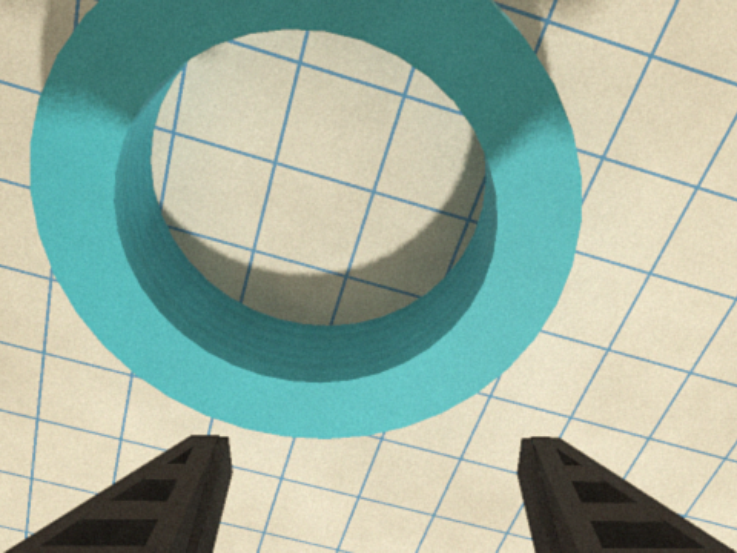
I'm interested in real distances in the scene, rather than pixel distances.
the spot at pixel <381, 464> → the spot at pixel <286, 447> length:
2.7 cm
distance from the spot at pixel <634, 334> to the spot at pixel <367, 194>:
7.6 cm
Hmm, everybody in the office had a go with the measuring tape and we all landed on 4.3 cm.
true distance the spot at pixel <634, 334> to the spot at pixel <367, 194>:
4.3 cm
